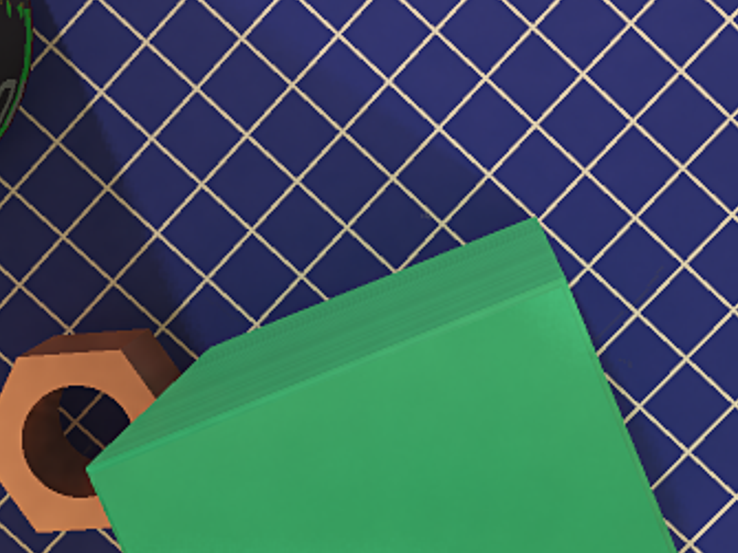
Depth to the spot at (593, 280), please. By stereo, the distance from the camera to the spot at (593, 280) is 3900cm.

I think there's been a mix-up: it looks like 16cm, not 3900cm.

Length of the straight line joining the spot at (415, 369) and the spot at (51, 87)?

Around 8.4cm.

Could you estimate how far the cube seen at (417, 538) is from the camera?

About 11.3cm from the camera.

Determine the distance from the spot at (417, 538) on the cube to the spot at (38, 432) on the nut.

Around 7.5cm, point to point.

